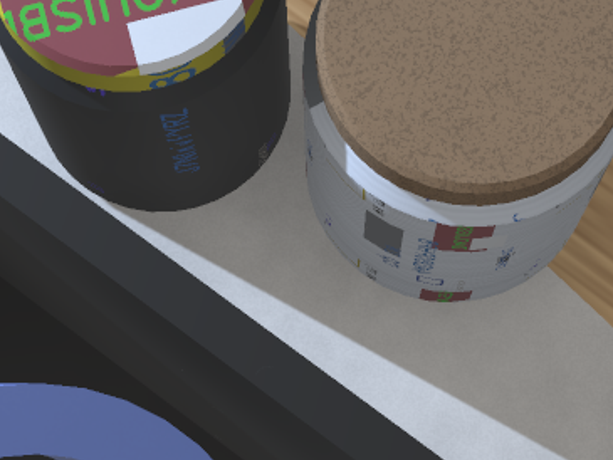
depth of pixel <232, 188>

approximately 54.1 cm

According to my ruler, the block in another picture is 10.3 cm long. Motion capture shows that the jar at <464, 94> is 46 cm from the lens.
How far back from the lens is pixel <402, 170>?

approximately 45.6 cm

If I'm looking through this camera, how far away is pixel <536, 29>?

approximately 46.4 cm

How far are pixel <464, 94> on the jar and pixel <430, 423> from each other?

approximately 13.7 cm

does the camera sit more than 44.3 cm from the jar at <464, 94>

yep

